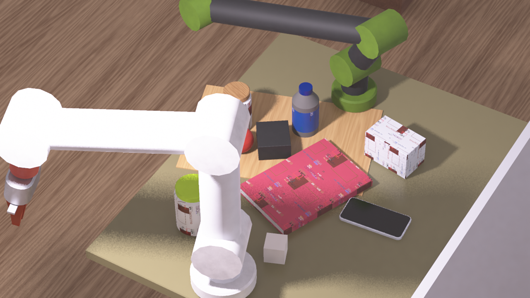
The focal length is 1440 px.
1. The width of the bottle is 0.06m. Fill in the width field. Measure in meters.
0.06
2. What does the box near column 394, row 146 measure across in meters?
0.1
